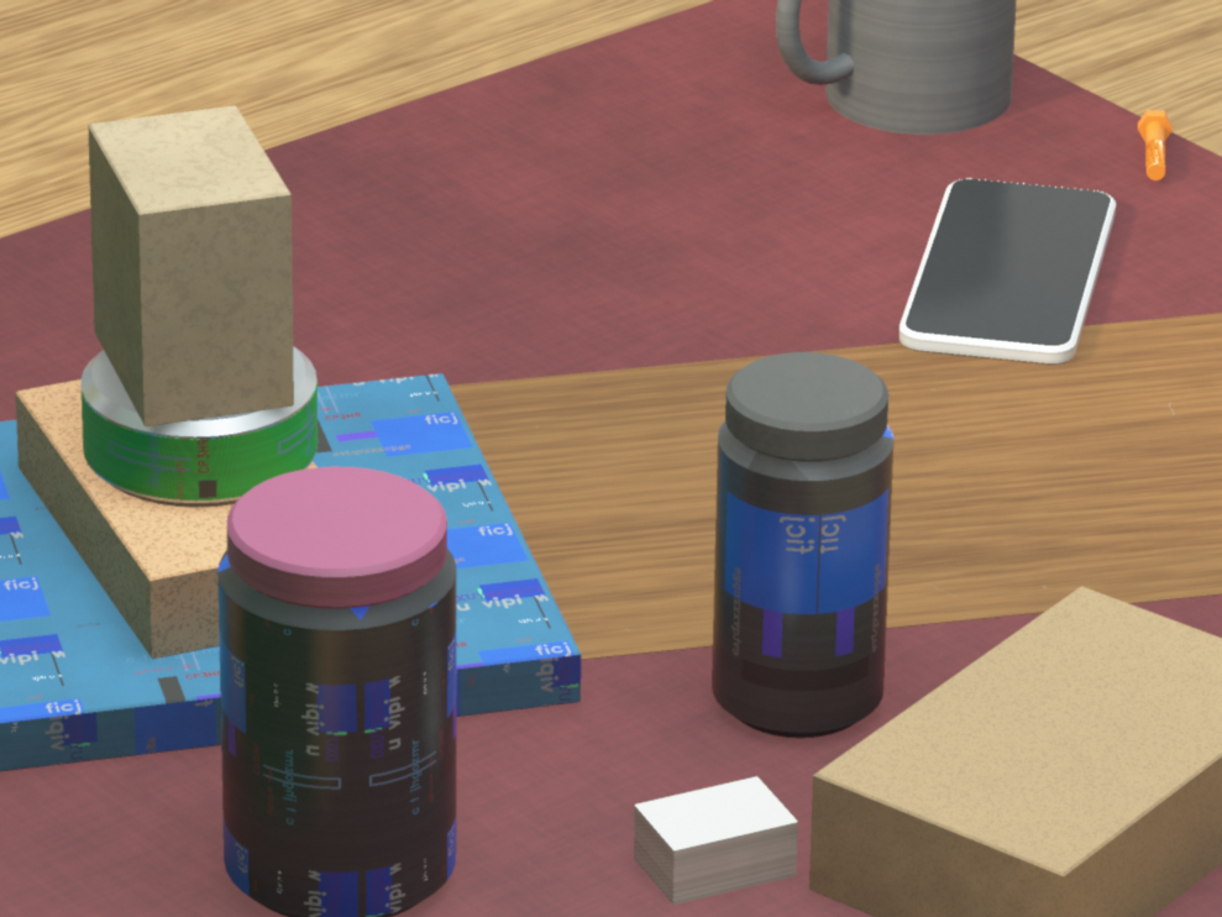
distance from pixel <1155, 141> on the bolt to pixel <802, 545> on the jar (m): 0.5
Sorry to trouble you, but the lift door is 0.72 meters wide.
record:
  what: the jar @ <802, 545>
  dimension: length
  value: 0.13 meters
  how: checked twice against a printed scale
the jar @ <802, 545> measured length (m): 0.13
